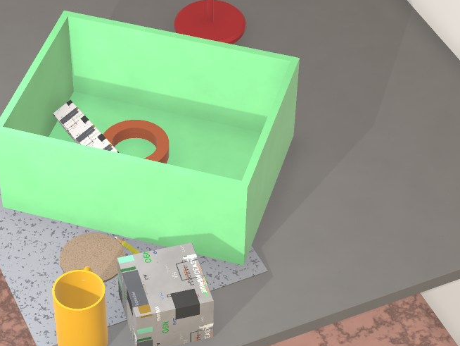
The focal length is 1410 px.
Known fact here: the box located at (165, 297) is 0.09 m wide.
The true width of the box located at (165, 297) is 0.09 m.
